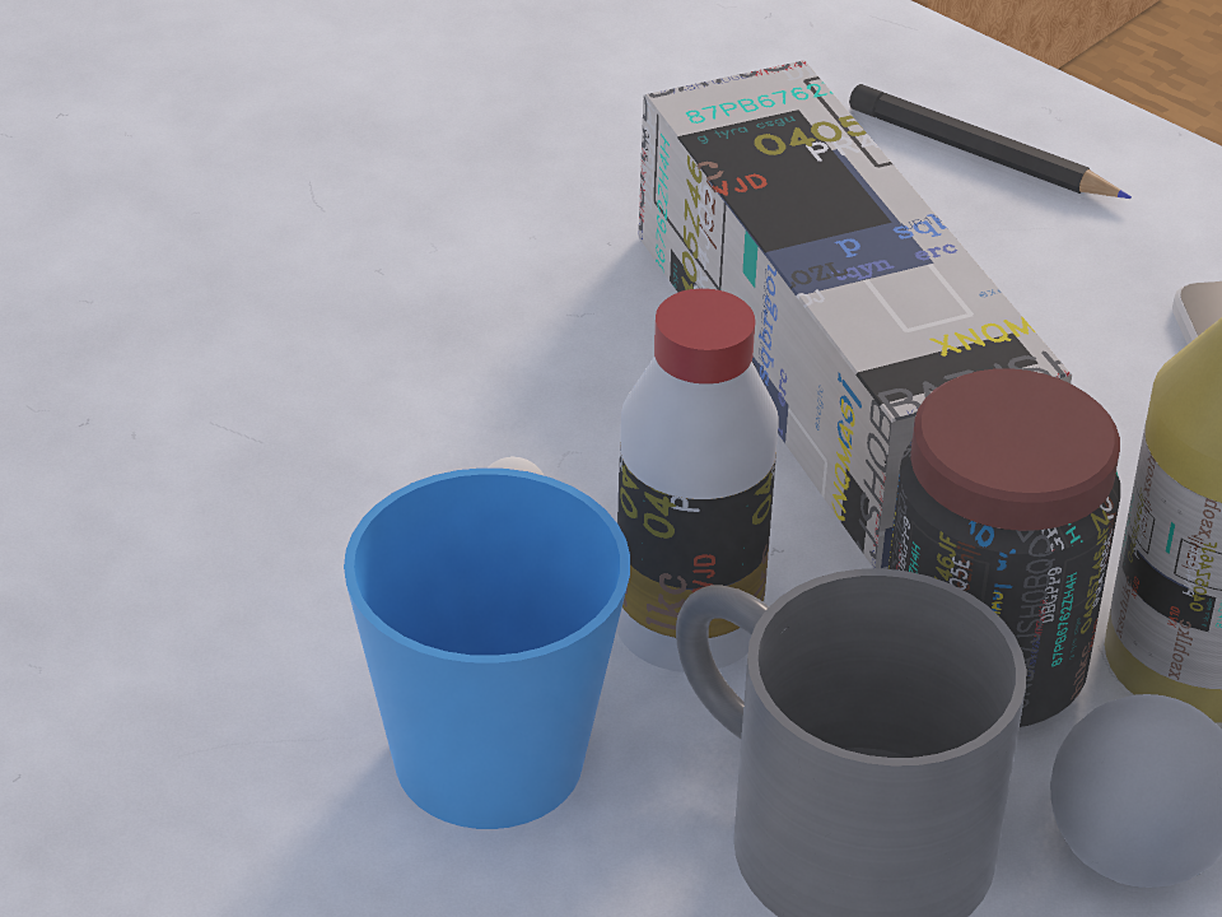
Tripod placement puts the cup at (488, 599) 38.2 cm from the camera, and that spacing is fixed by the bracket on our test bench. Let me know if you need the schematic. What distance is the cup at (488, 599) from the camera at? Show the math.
Distance ≈ 38.2 cm (as stated)
There's nothing to calculate: the depth is 38.2 cm.
